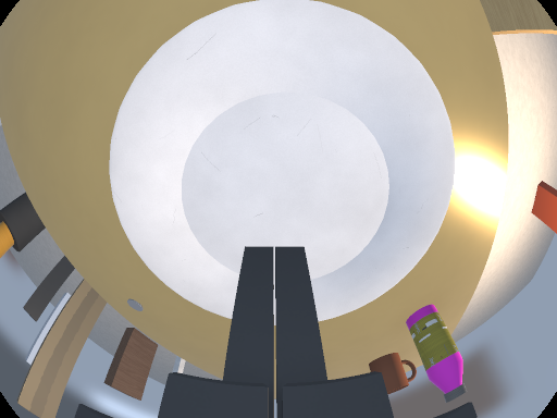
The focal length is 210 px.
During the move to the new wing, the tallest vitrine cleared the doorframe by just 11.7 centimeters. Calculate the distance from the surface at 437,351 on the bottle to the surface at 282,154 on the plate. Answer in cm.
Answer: About 28.9 centimeters
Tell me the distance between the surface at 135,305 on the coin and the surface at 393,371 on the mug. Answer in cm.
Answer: About 44.9 centimeters
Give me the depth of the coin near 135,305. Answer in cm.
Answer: About 20.3 centimeters
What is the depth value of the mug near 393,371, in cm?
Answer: About 26.5 centimeters
